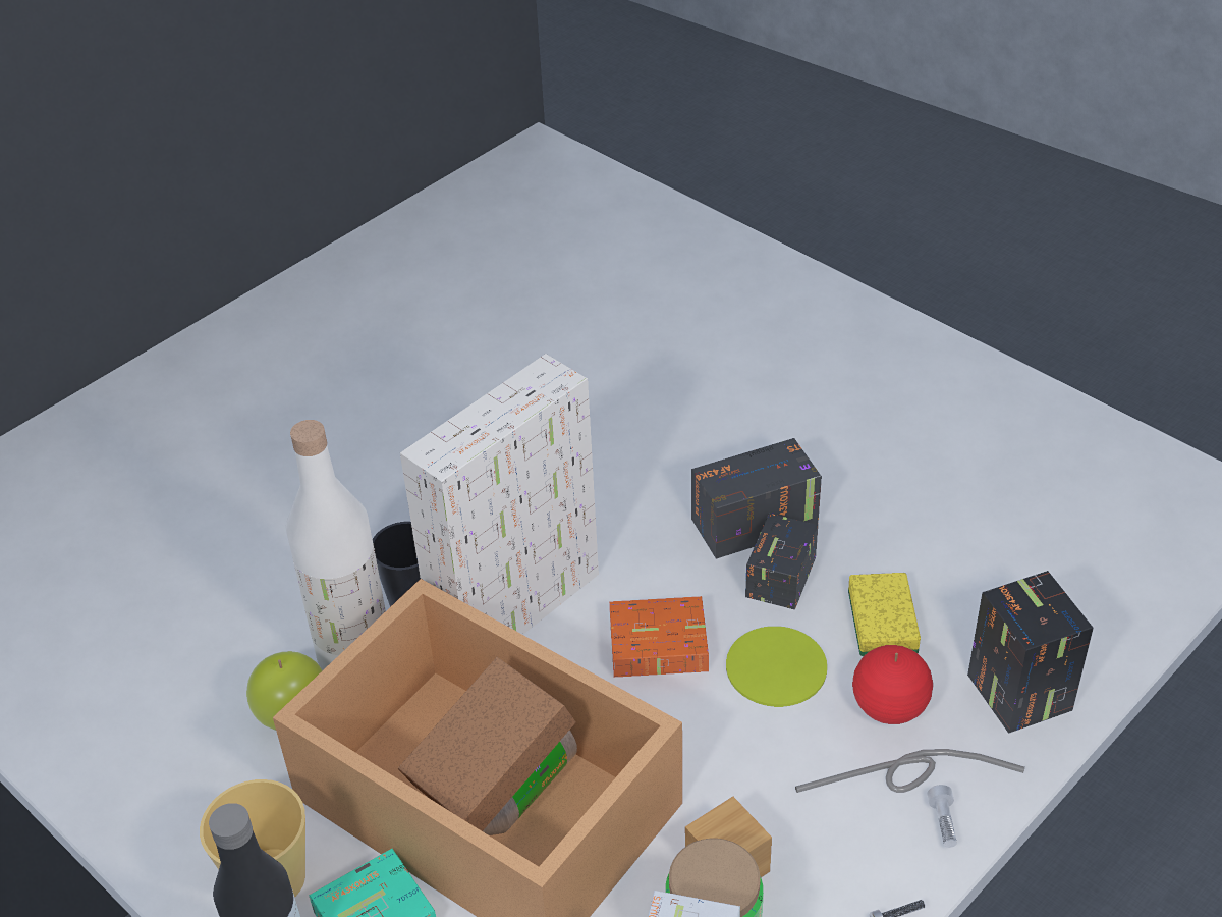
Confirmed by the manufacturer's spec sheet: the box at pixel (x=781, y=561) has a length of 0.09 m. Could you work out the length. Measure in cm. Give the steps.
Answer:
Physical size ≈ 9.0 cm (your figure)
Answer: 9.0 cm
